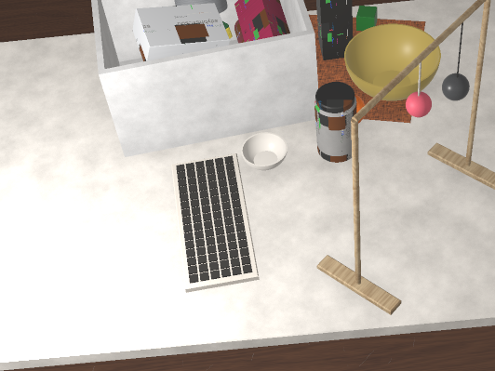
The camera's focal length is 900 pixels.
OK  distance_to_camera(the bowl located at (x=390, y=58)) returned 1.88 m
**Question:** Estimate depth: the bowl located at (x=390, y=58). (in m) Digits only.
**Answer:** 1.88

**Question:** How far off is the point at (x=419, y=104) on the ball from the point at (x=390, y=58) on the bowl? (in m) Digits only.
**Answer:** 0.55

